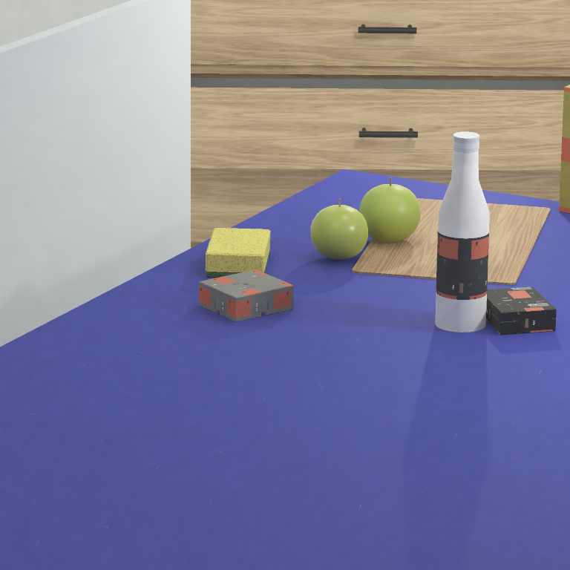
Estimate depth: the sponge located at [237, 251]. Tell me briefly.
Around 353cm.
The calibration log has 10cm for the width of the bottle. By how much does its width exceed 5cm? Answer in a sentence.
That comes to 5cm.
